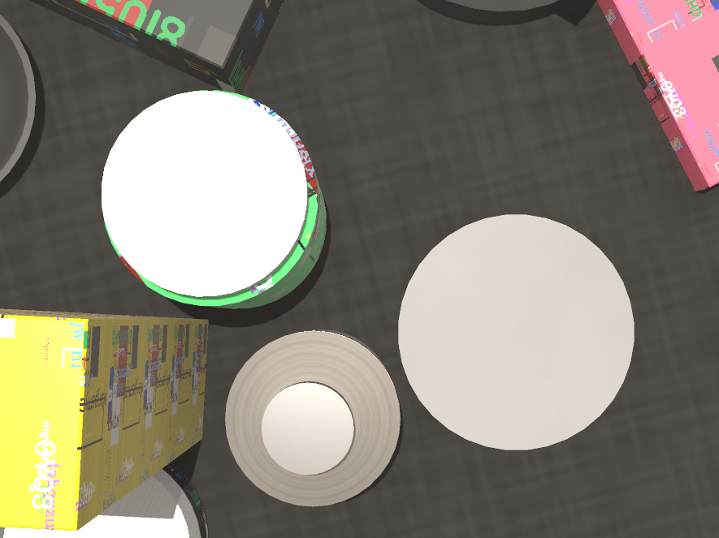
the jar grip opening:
8cm
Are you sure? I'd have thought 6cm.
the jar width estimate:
8cm
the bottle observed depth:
48cm
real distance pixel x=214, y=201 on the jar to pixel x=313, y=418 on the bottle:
8cm
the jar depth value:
50cm
